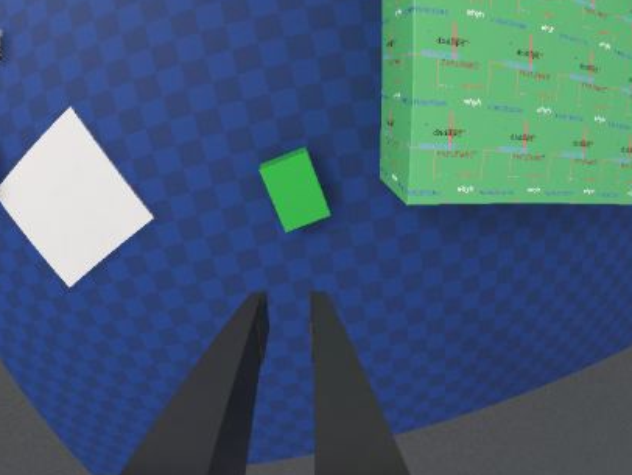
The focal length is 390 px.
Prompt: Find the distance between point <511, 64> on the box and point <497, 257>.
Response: 18.2 cm.

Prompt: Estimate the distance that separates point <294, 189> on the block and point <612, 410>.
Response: 236.2 cm.

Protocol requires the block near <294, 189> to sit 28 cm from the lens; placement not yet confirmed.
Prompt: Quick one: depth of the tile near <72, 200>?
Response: 26.4 cm.

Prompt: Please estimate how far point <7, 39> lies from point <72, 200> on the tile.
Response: 14.3 cm.

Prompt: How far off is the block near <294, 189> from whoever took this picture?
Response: 26.4 cm.

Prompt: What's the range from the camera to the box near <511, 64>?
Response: 19.8 cm.

